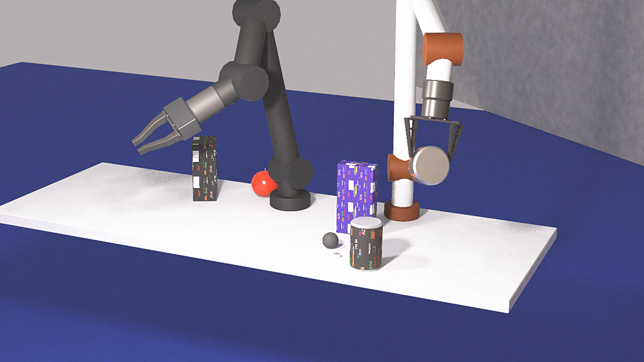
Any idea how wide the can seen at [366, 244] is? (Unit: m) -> 0.07 meters
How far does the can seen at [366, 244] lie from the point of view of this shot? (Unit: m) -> 2.37 meters
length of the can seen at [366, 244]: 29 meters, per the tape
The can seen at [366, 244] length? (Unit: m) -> 29 meters can't be right. It looks like about 0.12 meters.
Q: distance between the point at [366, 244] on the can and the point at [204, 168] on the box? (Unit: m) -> 0.65 meters
